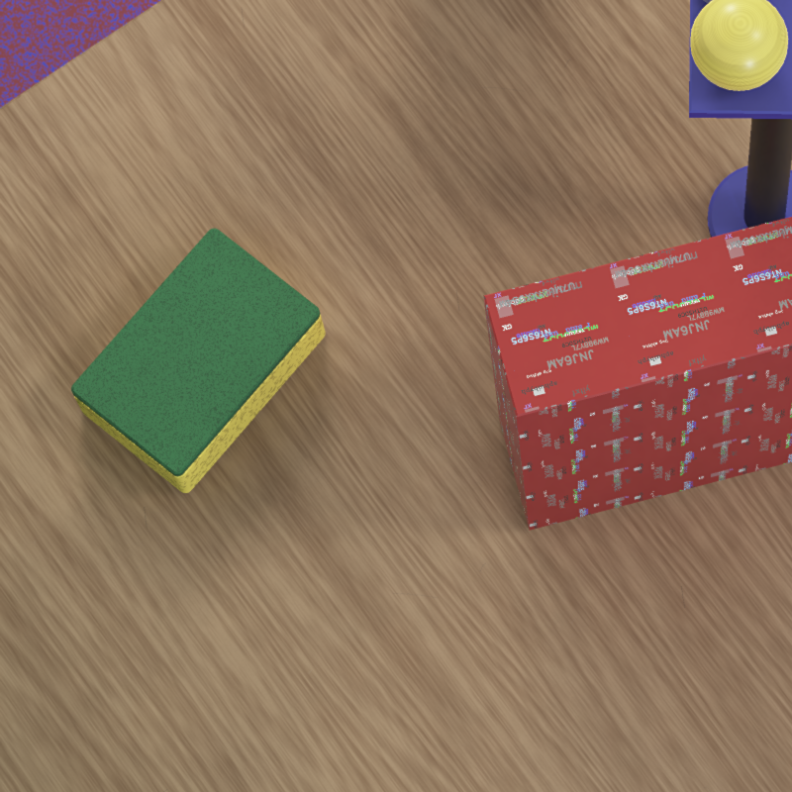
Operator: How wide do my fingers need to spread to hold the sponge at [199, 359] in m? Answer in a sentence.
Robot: It measures about 0.08 metres.
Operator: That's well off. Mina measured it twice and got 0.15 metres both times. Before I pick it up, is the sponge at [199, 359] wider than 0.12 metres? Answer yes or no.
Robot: yes
